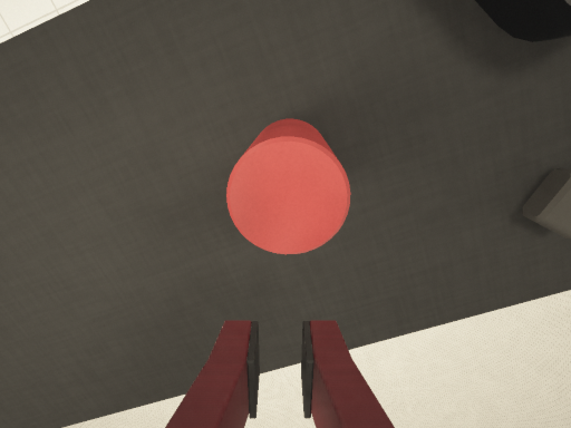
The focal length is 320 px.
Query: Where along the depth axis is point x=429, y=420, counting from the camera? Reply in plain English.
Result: The distance between the lens and point x=429, y=420 is 157.6 cm.
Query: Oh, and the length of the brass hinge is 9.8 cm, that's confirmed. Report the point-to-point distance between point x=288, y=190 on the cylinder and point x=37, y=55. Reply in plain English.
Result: The vector from point x=288, y=190 on the cylinder to point x=37, y=55 has a length of 16.1 cm.
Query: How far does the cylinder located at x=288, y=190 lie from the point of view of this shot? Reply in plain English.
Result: Relative to the camera, the cylinder located at x=288, y=190 sits at a depth of 10.8 cm.
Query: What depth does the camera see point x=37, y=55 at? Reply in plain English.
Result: The z-distance from the camera to point x=37, y=55 is 16.6 cm.
